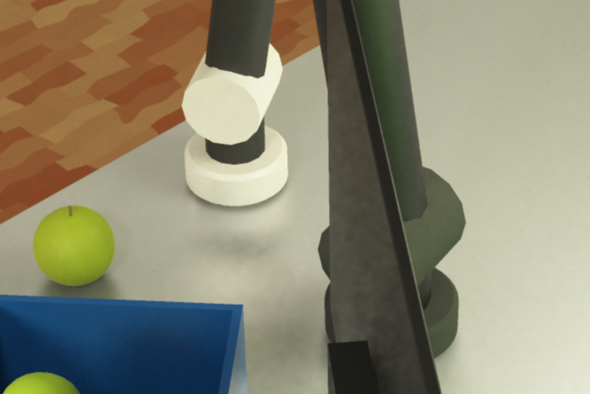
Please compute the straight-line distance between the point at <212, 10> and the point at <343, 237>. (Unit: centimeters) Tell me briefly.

Somewhere around 41.5 cm.

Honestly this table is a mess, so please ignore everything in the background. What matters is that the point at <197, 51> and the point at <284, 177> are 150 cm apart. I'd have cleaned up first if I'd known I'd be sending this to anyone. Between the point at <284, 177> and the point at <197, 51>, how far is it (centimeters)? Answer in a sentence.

No need to estimate: it's 150 cm.

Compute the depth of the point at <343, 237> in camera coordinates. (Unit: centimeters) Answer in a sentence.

It's 141.6 cm away.

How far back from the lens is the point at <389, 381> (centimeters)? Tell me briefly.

Depth: 118.5 cm.

